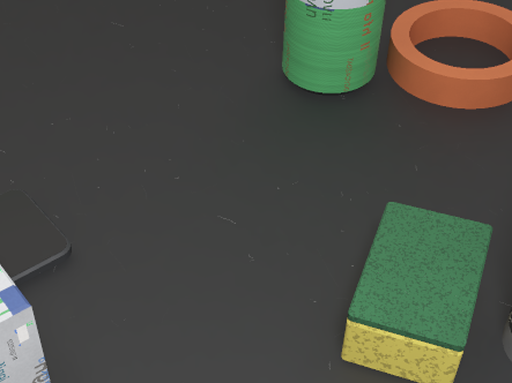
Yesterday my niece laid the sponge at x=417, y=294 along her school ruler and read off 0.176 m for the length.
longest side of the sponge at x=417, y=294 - 0.176 m
